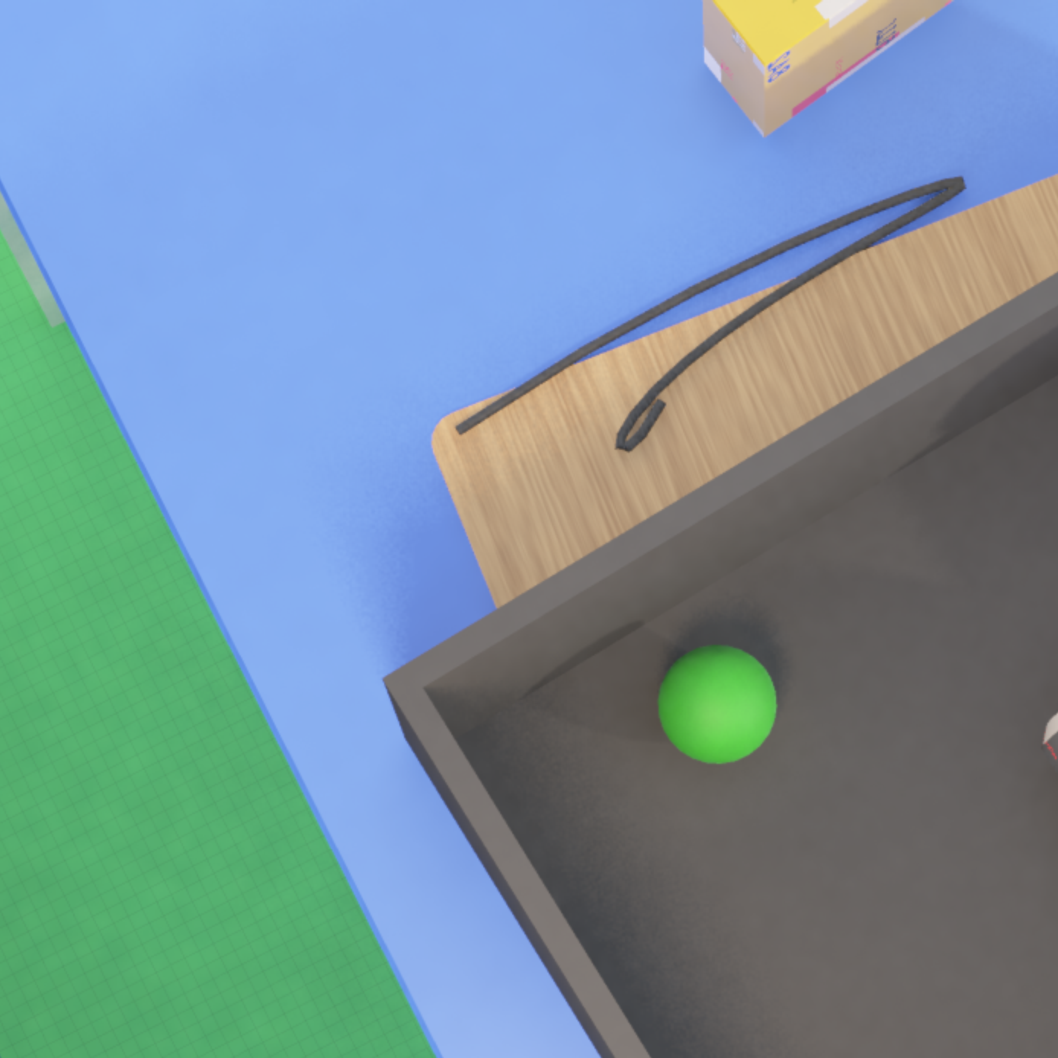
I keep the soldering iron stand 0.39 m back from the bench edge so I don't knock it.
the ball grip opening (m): 0.04
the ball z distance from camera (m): 1.87
